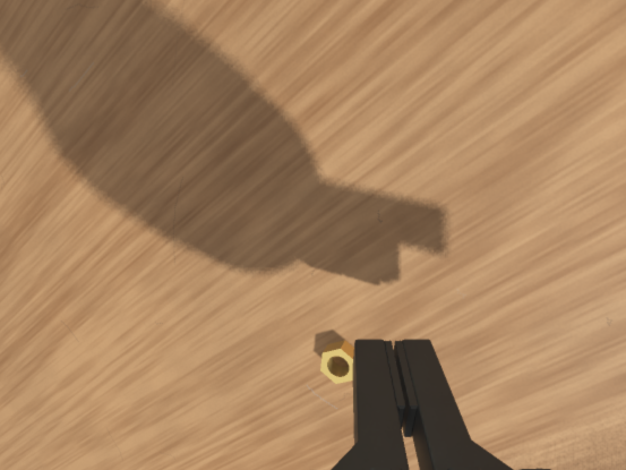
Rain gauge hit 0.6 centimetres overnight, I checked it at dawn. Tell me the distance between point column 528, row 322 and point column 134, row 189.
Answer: 15.3 centimetres
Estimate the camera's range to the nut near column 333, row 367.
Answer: 16.6 centimetres
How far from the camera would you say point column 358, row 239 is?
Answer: 15.3 centimetres
